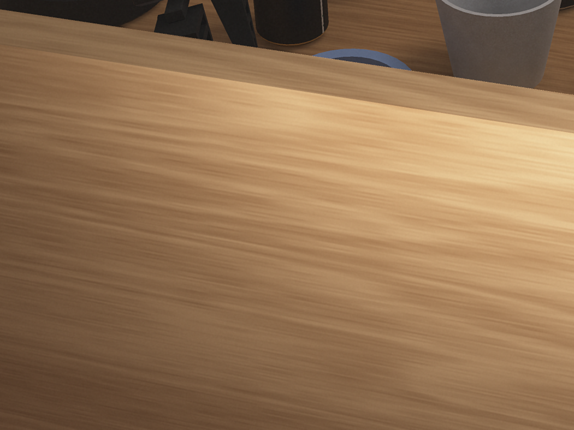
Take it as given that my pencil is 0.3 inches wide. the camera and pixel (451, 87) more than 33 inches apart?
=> no
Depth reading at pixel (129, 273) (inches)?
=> Seen from the camera, pixel (129, 273) lies at a depth of 28.4 inches.
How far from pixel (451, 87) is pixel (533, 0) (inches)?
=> Between pixel (533, 0) and pixel (451, 87), the distance is 29.3 inches.
